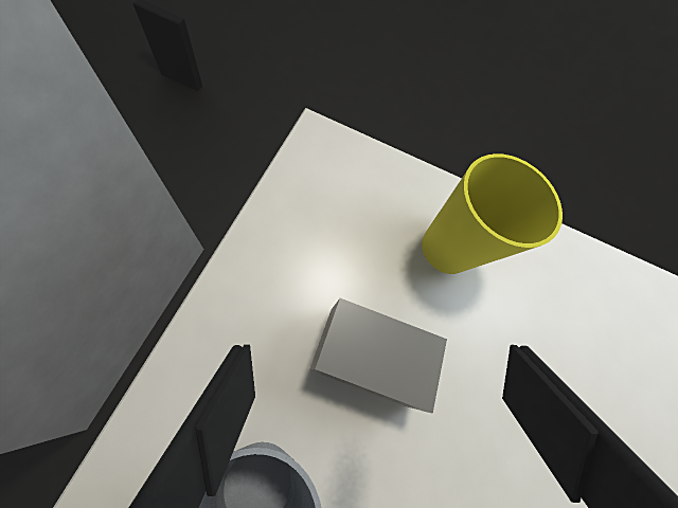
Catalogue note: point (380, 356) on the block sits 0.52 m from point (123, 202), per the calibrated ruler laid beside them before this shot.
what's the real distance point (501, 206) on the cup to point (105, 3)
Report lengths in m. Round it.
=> 1.64 m
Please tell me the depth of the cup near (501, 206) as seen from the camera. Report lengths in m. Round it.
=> 0.22 m
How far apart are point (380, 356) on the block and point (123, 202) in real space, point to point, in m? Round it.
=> 0.52 m
